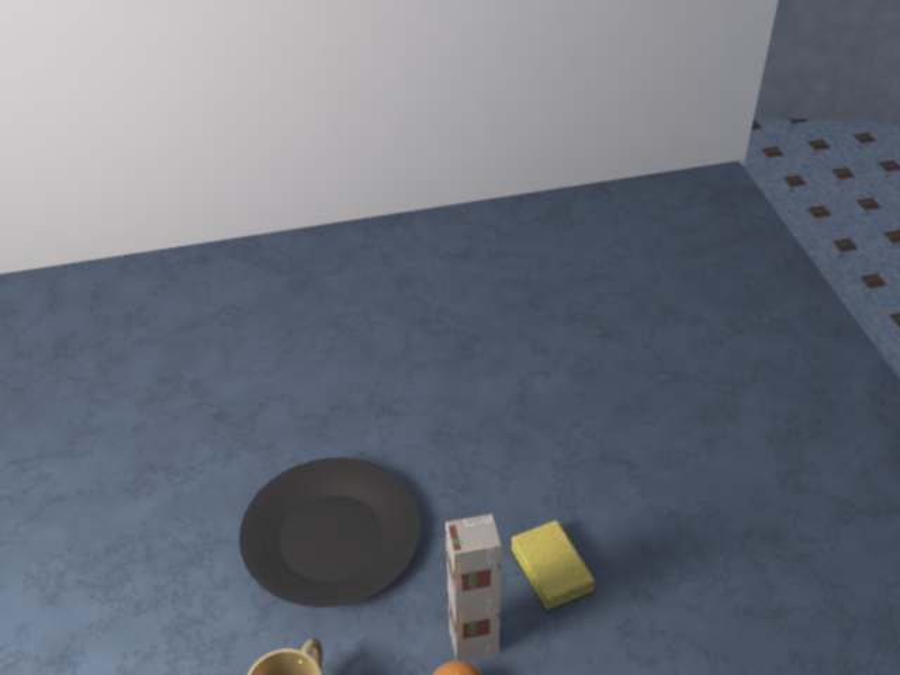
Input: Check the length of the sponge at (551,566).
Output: 97 mm.
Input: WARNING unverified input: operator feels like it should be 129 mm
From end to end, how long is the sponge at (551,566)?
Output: 97 mm.
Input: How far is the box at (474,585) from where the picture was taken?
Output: 1100 mm.
